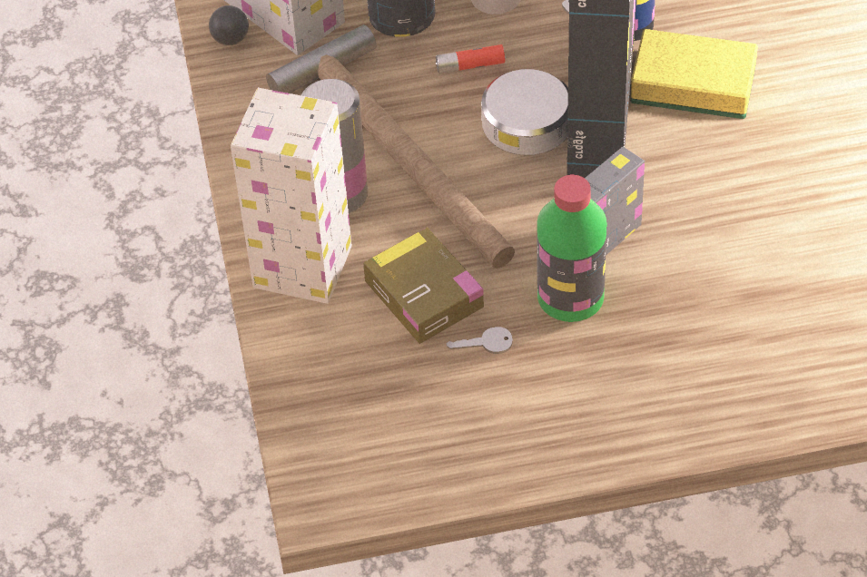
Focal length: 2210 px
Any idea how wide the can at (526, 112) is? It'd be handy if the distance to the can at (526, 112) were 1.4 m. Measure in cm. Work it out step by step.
Depth ≈ 204.9 cm
Endpoints: (481, 112), (566, 112)
Size in the image = 566 - 481 = 85 px
True size = depth · size in the image / focal length = 204.9 · 85 / 2210 = 7.9 cm
